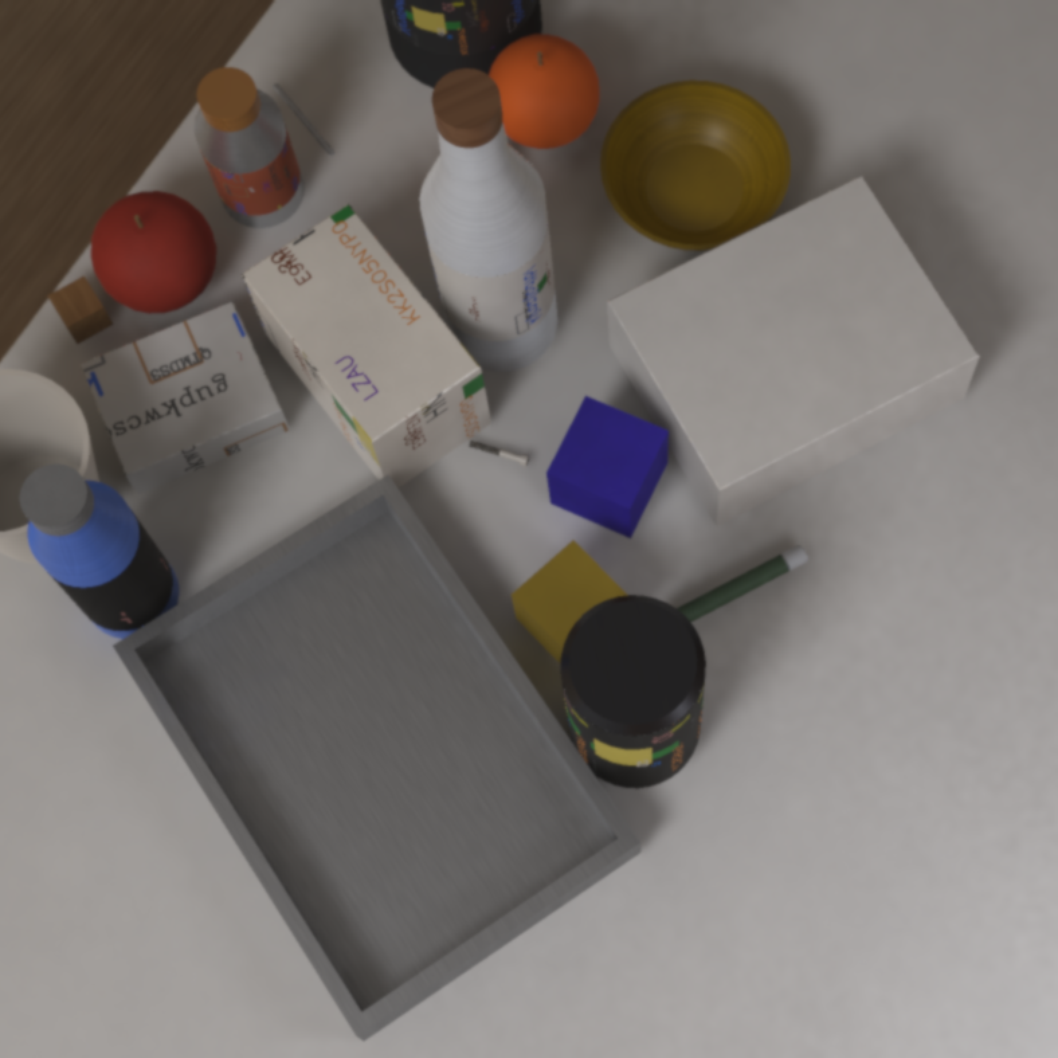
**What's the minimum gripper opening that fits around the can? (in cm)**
Probably around 6.2 centimetres.

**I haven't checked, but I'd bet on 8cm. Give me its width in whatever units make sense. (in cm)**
6.2 centimetres wide.

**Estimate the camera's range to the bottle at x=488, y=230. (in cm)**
Roughly 98 centimetres.

